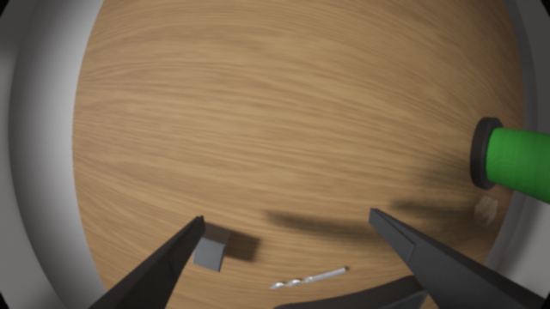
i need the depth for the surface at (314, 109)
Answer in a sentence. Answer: Along the camera's viewing axis, the surface at (314, 109) is 12.6 centimetres out.
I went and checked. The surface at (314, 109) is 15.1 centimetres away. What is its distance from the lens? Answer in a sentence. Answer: Seen from the camera, the surface at (314, 109) lies at a depth of 15.1 centimetres.
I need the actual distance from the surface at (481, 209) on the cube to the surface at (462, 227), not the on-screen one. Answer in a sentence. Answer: The vector from the surface at (481, 209) on the cube to the surface at (462, 227) has a length of 4.2 centimetres.
